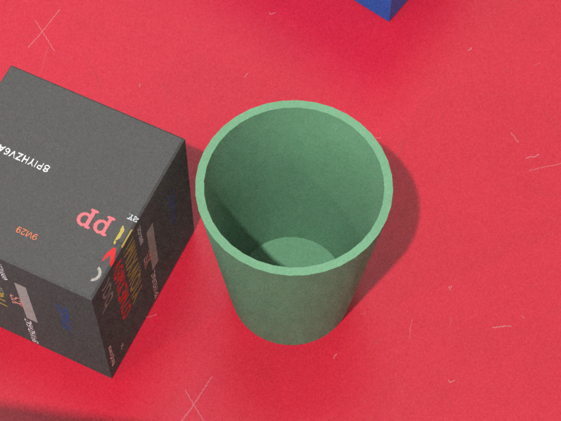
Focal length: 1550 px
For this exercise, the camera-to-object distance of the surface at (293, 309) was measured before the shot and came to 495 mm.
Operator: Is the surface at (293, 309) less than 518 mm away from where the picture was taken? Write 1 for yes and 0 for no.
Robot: 1
